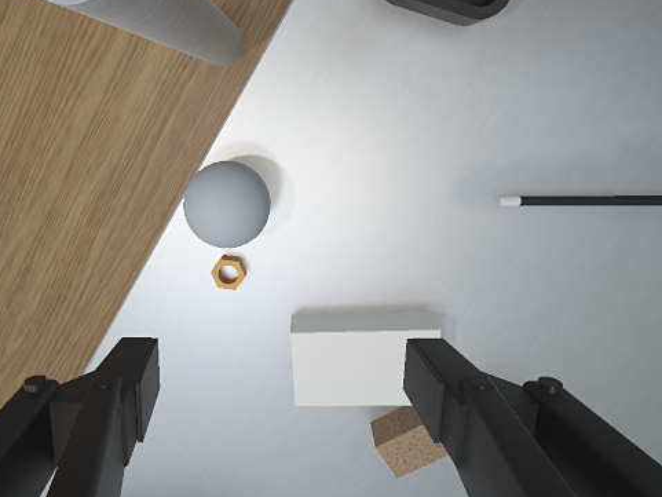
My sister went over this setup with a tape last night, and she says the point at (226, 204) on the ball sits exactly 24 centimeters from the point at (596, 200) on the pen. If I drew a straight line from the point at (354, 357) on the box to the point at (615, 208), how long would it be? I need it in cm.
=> 19.8
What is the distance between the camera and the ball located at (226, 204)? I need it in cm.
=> 28.4
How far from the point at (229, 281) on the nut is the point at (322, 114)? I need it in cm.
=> 13.7
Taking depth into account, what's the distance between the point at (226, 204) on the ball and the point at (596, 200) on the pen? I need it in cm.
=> 24
